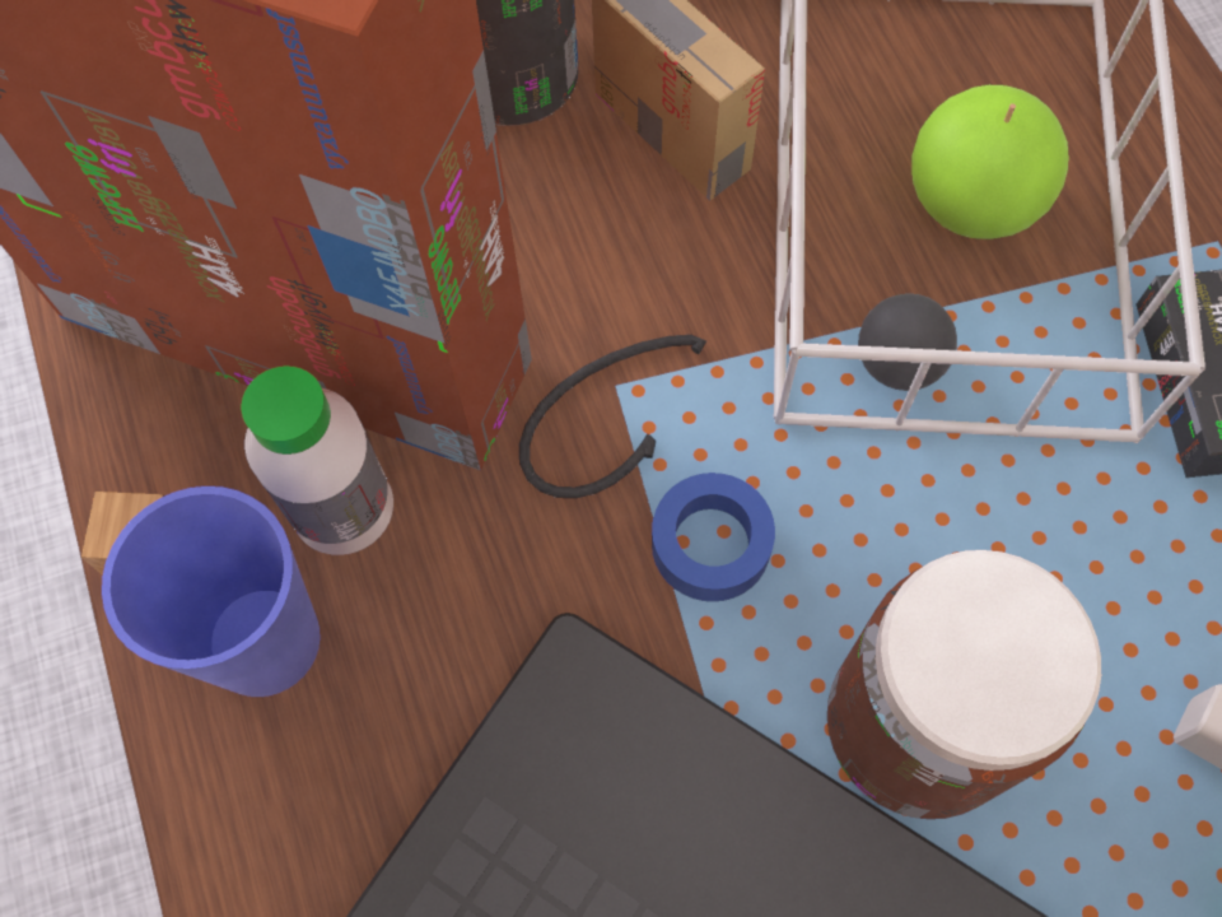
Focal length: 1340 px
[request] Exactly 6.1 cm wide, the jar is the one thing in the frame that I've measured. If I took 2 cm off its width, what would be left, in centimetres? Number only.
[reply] 4.1
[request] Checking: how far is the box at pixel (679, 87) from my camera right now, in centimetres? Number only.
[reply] 47.5
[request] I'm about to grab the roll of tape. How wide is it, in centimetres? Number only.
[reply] 4.1
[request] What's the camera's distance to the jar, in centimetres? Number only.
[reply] 34.7
